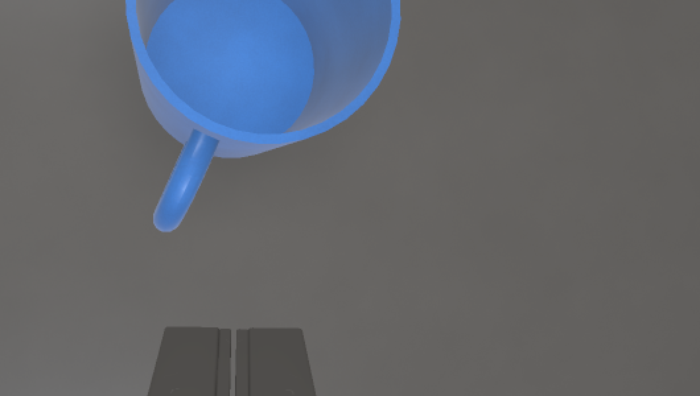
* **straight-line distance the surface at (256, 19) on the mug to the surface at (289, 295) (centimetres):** 13.1
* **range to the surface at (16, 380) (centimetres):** 29.3
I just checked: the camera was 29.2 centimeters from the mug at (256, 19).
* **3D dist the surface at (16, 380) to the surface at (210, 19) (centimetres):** 17.3
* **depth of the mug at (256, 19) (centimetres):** 29.2
